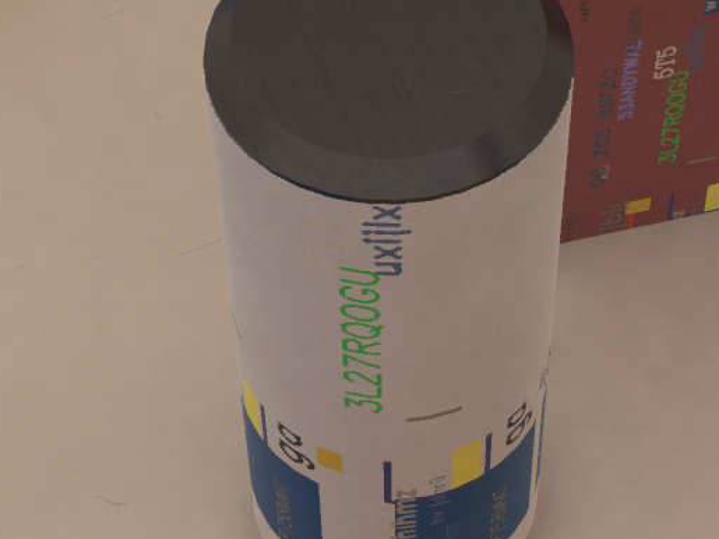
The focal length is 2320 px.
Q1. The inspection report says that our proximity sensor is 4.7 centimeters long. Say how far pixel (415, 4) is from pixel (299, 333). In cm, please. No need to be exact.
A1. 5 centimeters.

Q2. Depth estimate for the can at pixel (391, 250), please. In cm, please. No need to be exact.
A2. 33 centimeters.

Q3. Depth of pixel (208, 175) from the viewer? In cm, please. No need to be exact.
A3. 48 centimeters.

